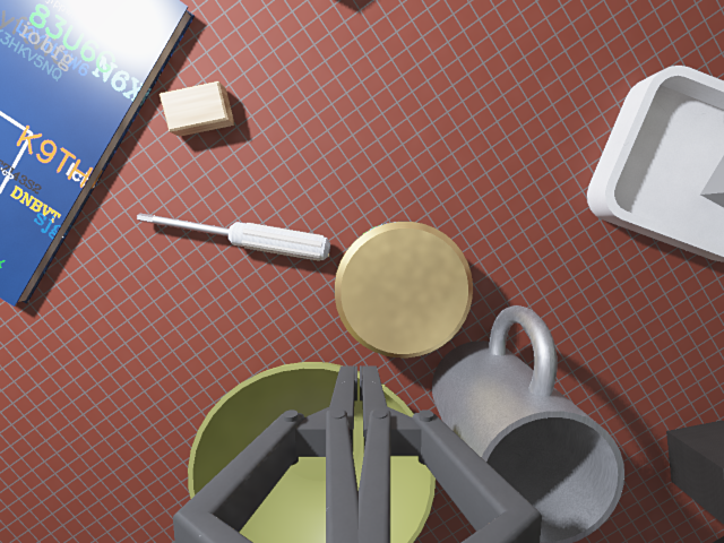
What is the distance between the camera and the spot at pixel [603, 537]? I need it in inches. 10.8 inches
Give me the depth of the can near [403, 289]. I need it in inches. 8.3 inches
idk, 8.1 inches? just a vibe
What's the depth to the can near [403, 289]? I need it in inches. 8.3 inches
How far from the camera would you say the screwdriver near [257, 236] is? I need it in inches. 8.9 inches
